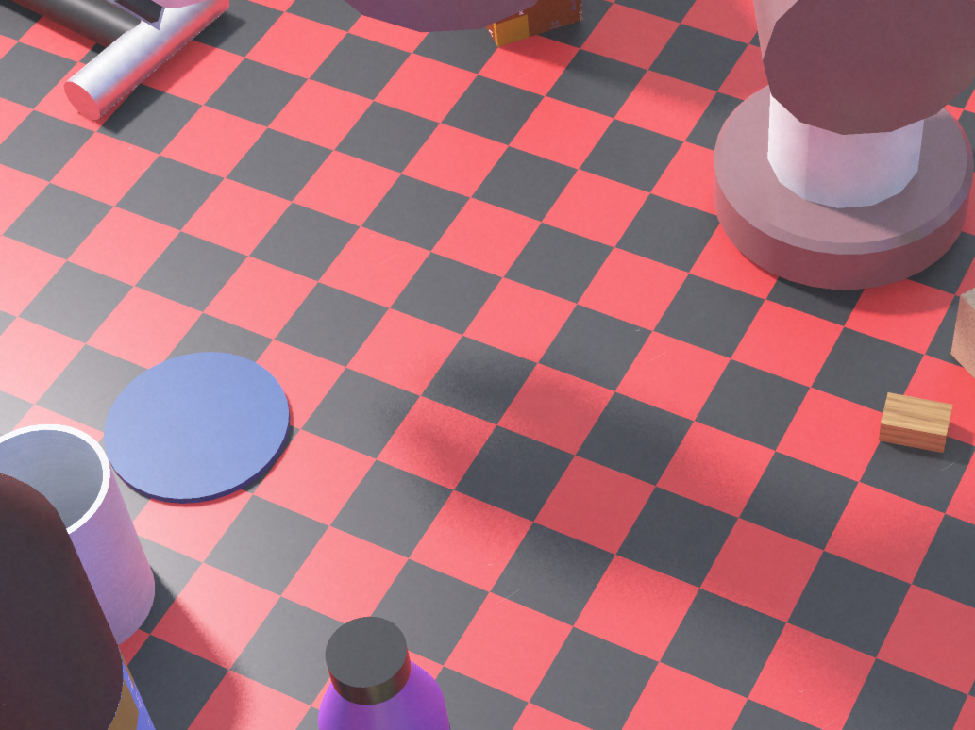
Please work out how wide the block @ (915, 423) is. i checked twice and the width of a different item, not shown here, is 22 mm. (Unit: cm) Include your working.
Distance ≈ 95.5 cm
Edges: (883, 416), (948, 428)
Size in the image = √((948 − 883)² + (428 − 416)²) = 66 px
Focal length ≈ 1980 px
Real size = distance × size in the image / focal length = 95.5 × 66 / 1980 = 3.2 cm
